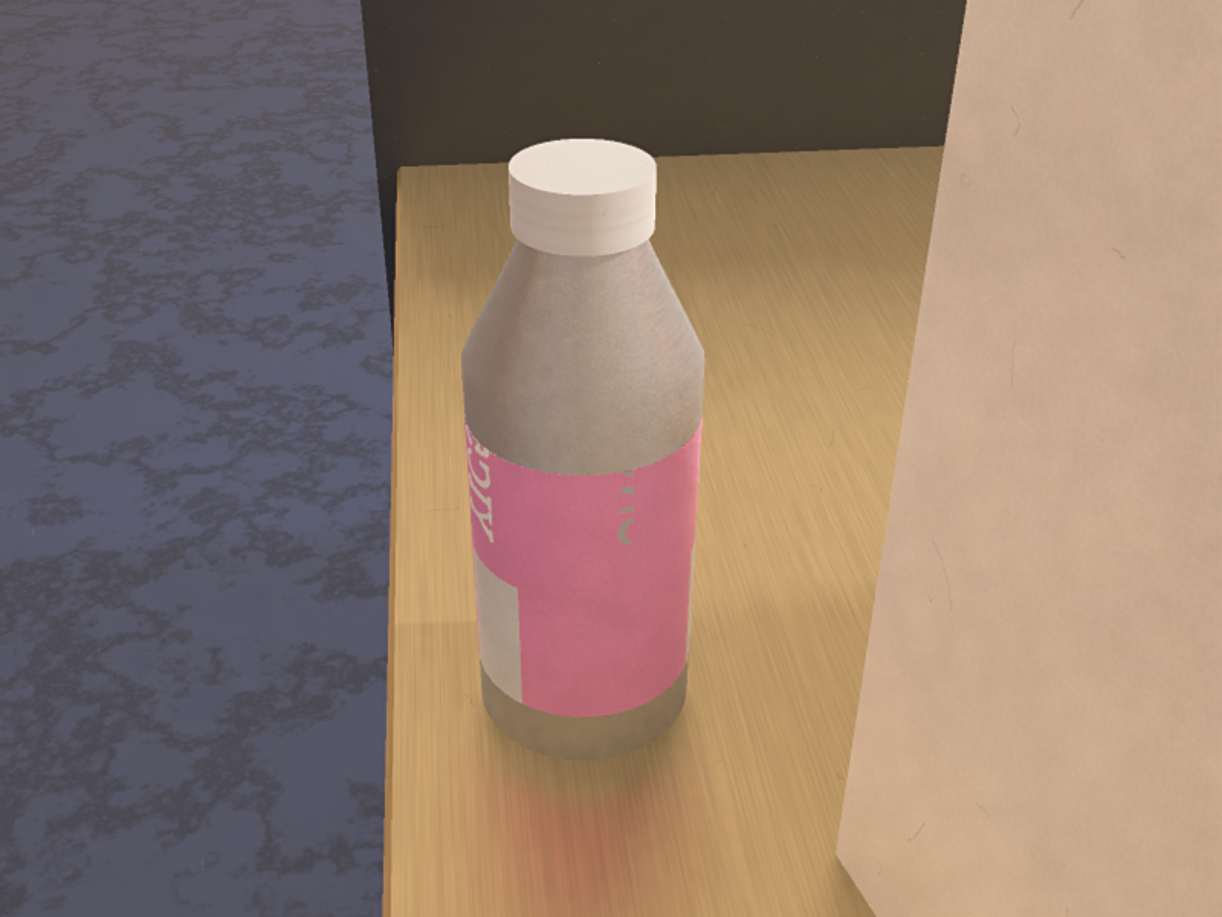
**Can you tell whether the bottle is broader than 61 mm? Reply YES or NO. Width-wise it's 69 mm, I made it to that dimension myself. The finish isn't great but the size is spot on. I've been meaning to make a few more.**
YES

